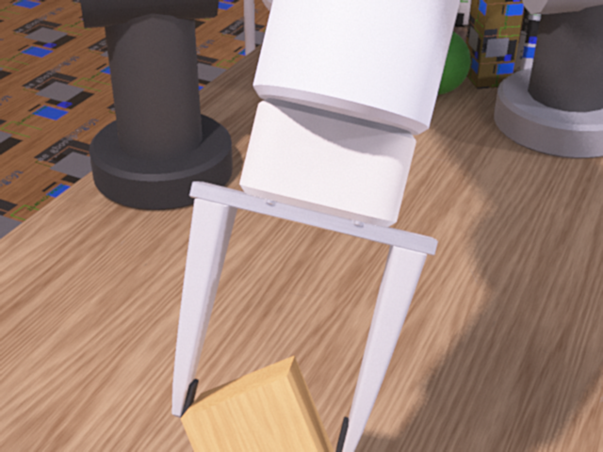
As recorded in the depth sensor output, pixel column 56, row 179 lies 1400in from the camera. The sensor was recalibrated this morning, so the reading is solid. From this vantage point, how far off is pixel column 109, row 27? ~26in.
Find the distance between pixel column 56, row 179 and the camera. That 1400in doesn't fit this picture. I'd estimate 87in.
